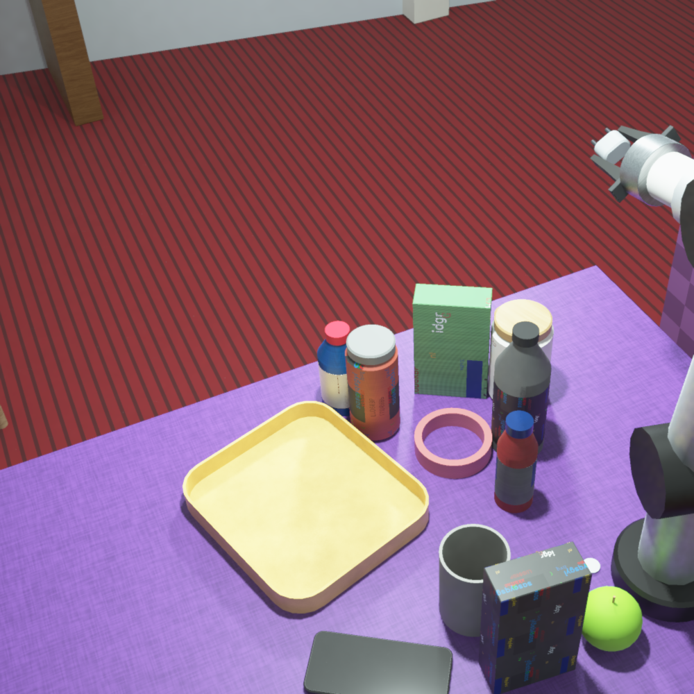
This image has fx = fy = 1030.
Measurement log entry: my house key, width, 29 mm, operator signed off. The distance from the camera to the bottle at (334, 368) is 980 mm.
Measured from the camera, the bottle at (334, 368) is 980 mm away.
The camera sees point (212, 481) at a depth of 971 mm.
